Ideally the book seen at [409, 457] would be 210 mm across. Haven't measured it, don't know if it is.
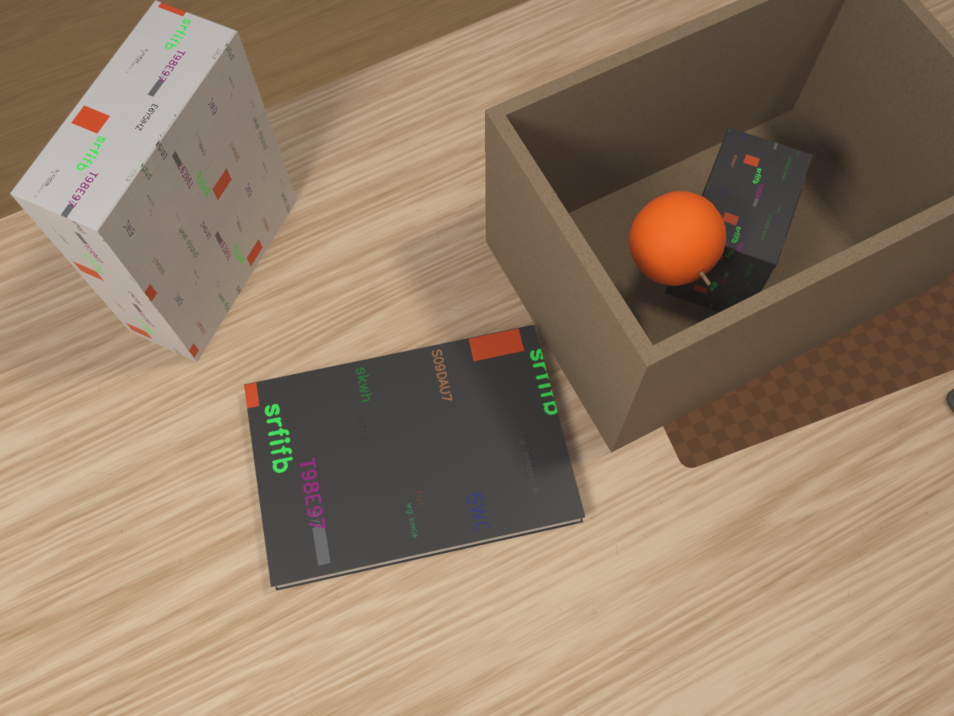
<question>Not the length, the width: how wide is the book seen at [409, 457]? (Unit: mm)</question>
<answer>153 millimetres</answer>
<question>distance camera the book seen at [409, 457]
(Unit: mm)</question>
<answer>675 millimetres</answer>
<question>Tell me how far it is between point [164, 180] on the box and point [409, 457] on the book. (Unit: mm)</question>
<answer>249 millimetres</answer>
